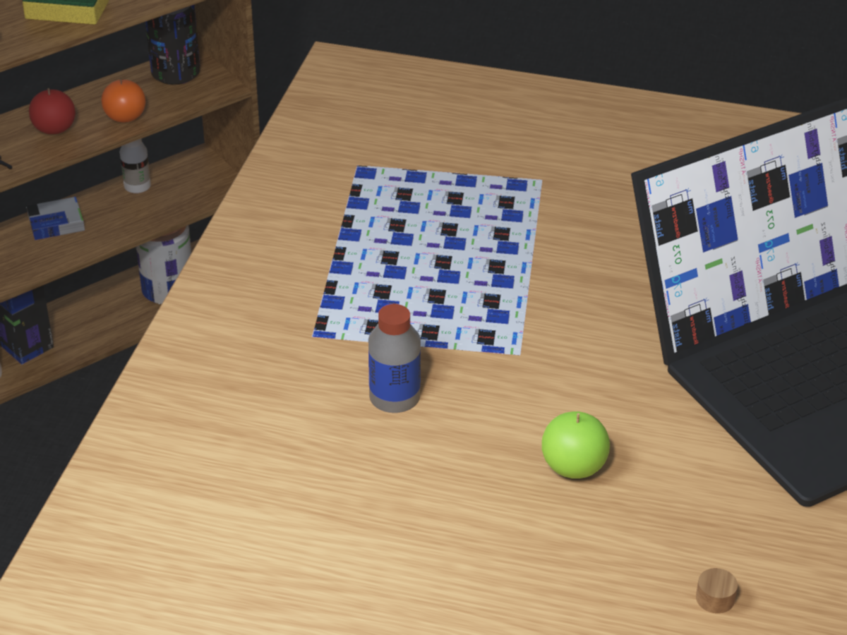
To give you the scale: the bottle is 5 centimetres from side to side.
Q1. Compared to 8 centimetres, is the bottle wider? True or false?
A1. False

